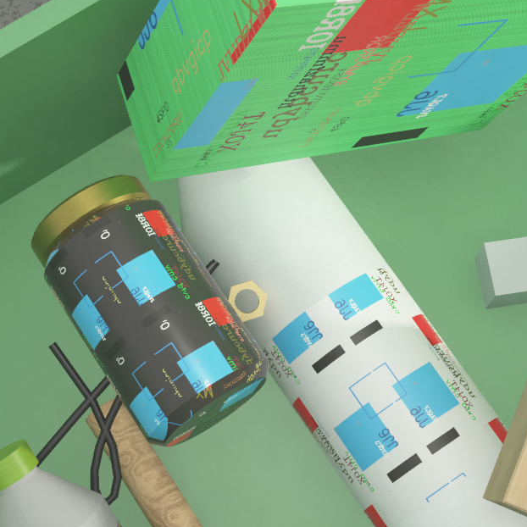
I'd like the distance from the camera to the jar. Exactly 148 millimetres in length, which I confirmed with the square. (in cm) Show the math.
Real span ≈ 14.8 cm (from the question)
Endpoints: (71, 195), (221, 420)
Span in pixels = √((221 - 71)² + (420 - 195)²) = 270 px
Focal length ≈ 1290 px
Distance = focal length · real span / span in pixels = 1290 · 14.8 / 270 = 70.7 cm
